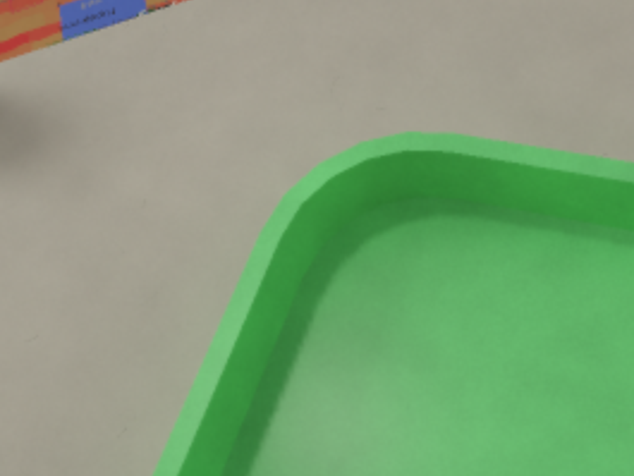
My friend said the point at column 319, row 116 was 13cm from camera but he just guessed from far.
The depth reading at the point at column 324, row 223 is 24cm.
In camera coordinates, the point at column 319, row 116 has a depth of 27.5cm.
